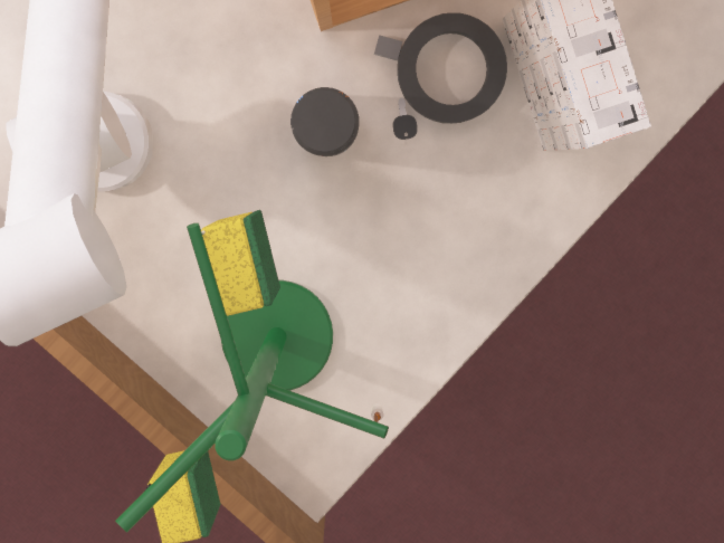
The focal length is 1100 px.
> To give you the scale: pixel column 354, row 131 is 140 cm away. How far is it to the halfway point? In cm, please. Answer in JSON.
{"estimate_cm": 70}
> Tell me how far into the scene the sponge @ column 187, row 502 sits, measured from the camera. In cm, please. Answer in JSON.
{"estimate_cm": 126.2}
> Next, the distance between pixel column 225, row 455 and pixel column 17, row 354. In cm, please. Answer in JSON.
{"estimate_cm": 176.3}
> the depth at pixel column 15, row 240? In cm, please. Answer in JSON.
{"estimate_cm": 100.1}
